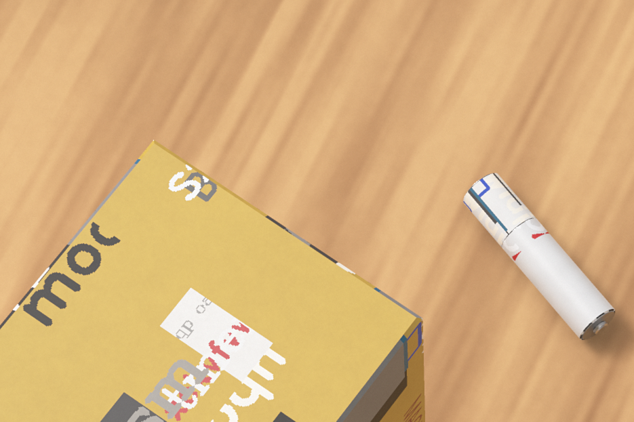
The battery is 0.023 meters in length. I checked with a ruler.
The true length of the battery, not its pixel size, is 0.023 meters.
